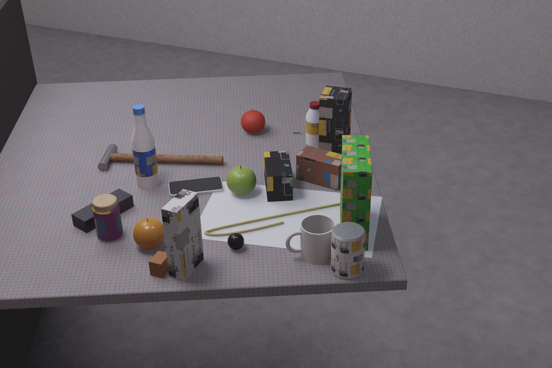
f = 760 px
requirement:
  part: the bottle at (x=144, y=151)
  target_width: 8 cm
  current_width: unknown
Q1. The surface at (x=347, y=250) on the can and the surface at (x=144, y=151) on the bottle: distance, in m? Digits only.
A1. 0.63

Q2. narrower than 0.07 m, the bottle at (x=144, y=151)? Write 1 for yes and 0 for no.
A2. 1

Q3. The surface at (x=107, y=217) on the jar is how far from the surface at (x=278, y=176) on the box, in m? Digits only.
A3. 0.44

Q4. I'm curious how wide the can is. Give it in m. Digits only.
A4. 0.07

